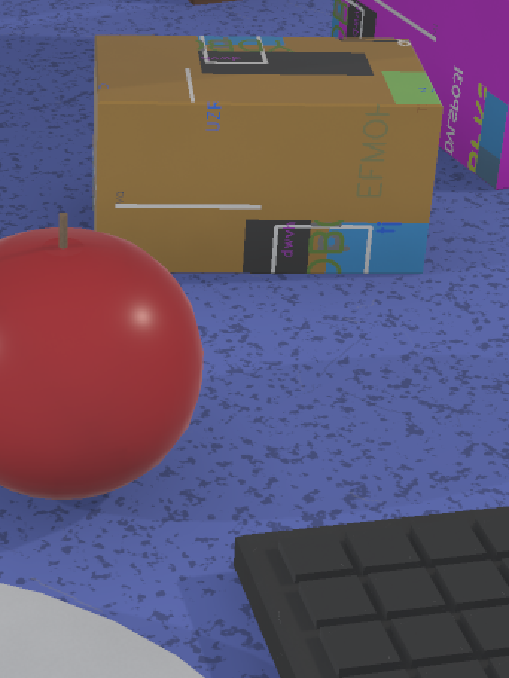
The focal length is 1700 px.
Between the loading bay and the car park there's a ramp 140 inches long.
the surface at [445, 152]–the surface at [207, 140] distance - 6.7 inches
